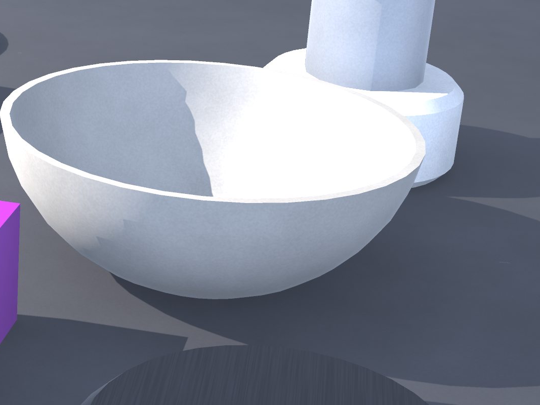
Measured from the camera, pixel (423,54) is 51.2 centimeters away.
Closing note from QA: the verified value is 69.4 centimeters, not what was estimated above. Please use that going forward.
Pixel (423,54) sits 69.4 centimeters from the camera.
